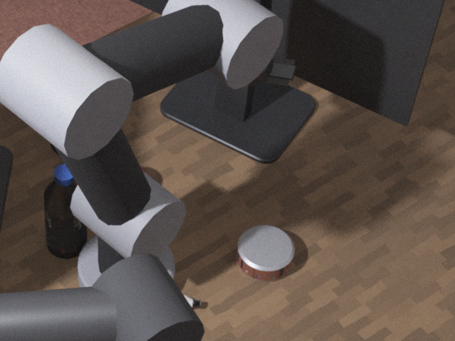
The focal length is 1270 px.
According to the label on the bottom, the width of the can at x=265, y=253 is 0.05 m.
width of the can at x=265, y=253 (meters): 0.05
